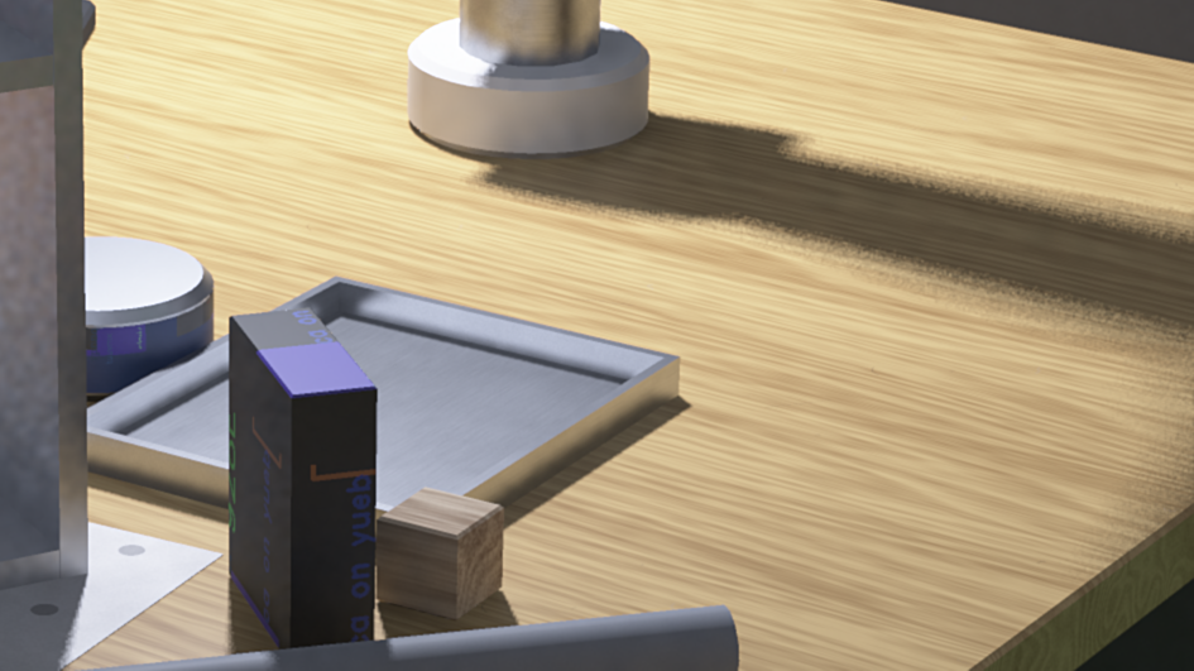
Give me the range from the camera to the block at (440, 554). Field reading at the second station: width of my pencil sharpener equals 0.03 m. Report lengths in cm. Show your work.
Physical size: about 4.1 cm
Edge pixels: (377, 551), (502, 555)
Size in the image = sqrt((502 - 377)^2 + (555 - 551)^2) = 125 px
Focal length: about 4360 px
Depth = focal length * physical size / size in the image = 4360 * 4.1 / 125 = 143.0 cm
